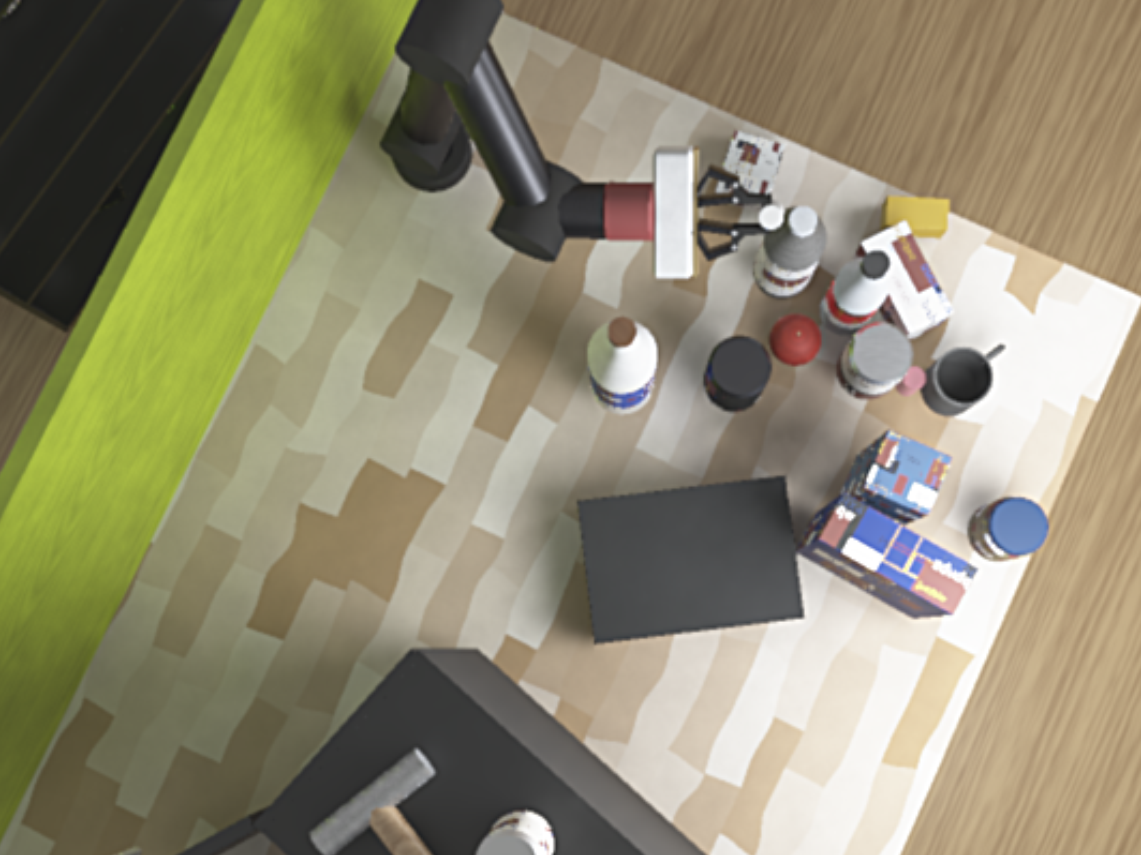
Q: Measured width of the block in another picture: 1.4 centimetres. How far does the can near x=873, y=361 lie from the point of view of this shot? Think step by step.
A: Real size: about 7.2 cm
Endpoints: (851, 338), (895, 382)
Size in the image = sqrt((895 - 851)^2 + (382 - 338)^2) = 62 px
Focal length: about 1450 px
Distance = focal length * real size / size in the image = 1450 * 7.2 / 62 = 168.4 cm
